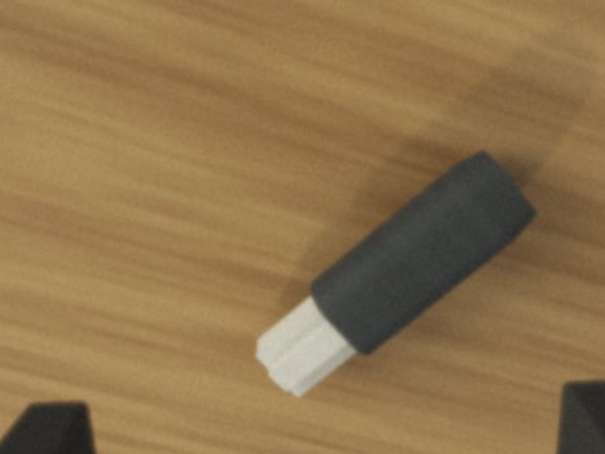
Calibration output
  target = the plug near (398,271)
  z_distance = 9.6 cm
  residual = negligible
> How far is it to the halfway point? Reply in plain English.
That comes to 4.8 cm.
